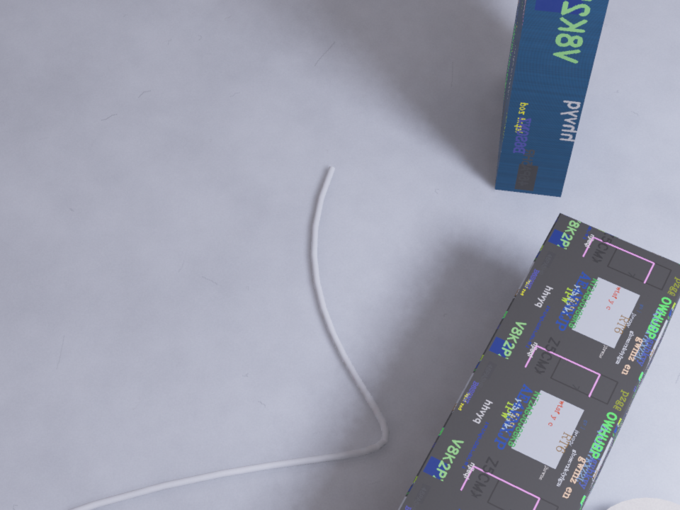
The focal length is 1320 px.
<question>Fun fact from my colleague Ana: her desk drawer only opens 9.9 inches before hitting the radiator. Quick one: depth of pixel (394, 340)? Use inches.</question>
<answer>25.8</answer>
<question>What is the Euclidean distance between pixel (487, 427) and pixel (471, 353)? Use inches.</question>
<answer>3.9</answer>
